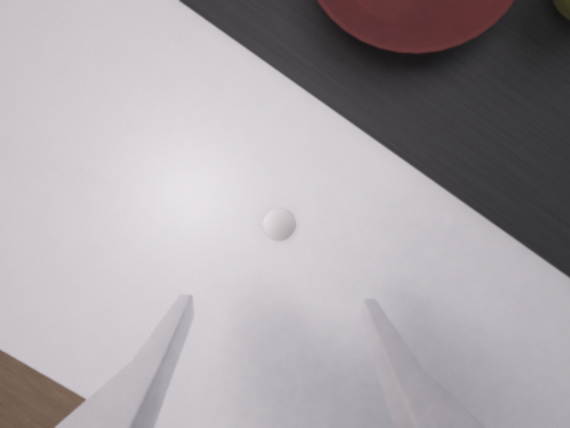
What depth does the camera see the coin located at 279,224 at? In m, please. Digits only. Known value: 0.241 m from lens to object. 0.241
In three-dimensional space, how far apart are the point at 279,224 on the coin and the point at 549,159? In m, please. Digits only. 0.192
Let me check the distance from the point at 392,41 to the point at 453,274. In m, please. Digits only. 0.162
